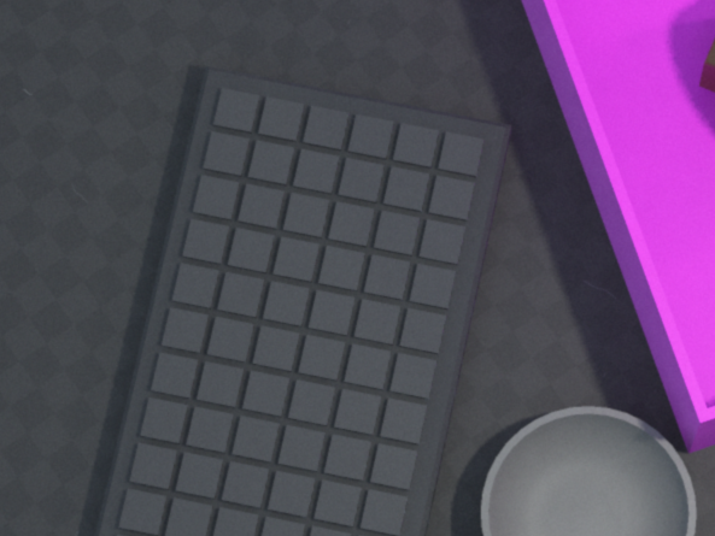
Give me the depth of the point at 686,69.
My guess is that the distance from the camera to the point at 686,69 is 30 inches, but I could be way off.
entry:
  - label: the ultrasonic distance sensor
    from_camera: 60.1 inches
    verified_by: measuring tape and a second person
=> ~44 inches
